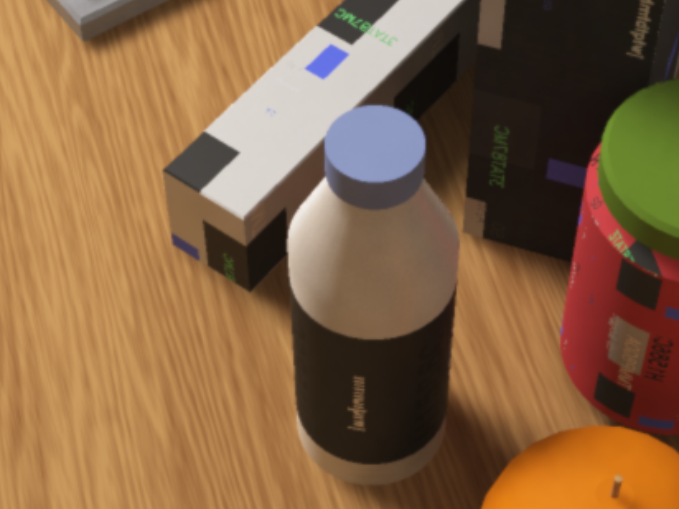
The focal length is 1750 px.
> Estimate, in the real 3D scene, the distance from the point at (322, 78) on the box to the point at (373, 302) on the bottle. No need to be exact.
Around 17cm.
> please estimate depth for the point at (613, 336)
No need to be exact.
Close to 60cm.
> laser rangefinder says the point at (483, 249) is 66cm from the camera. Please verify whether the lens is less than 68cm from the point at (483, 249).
Yes
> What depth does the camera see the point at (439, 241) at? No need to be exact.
Depth: 52cm.
